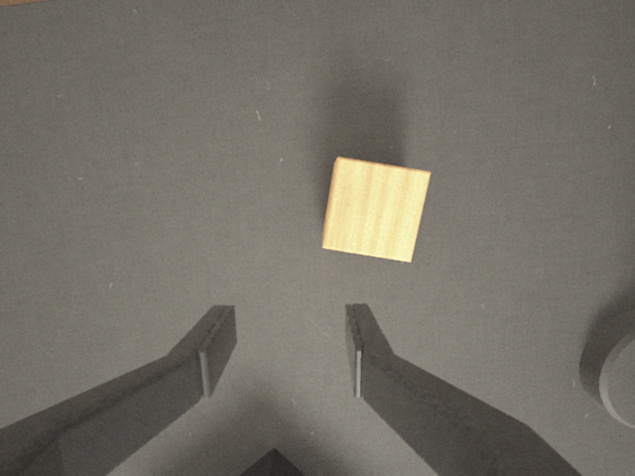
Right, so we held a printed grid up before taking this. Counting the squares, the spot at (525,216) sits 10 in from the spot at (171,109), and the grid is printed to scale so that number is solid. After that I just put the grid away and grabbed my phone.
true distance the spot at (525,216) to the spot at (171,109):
10 in.
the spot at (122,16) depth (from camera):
7.4 in.
